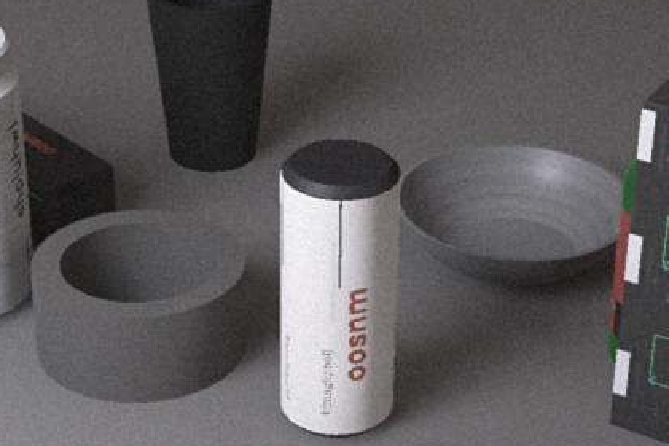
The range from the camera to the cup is 1068 mm.
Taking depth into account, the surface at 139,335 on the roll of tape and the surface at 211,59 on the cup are 230 mm apart.
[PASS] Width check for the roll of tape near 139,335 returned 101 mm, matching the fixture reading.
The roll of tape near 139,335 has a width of 101 mm.
